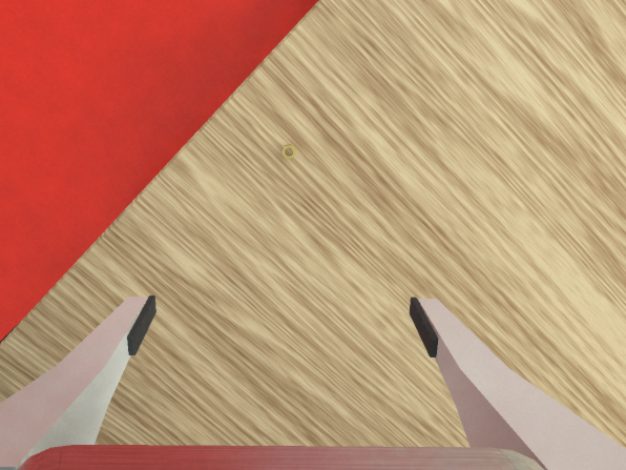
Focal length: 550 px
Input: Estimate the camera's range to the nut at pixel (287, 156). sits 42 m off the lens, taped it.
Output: I think there's been a mix-up: it looks like 42 cm, not 42 m.
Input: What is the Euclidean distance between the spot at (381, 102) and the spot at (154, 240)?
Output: 20.8 cm
